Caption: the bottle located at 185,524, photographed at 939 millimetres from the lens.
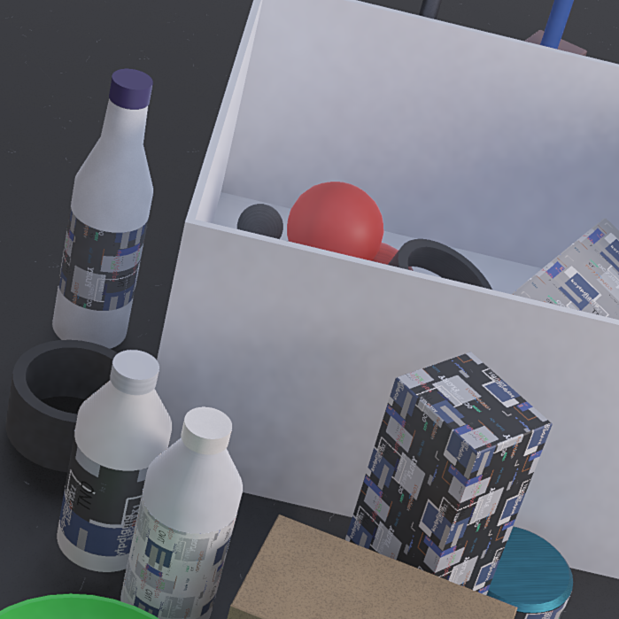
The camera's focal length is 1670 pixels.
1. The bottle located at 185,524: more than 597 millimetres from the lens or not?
yes
